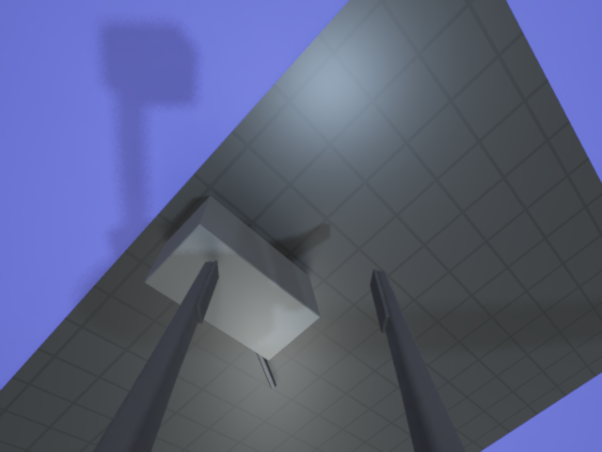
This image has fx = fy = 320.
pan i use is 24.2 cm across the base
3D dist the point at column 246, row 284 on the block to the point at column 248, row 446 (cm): 21.5
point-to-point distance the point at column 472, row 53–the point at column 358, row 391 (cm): 27.2
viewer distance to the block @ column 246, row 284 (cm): 17.6
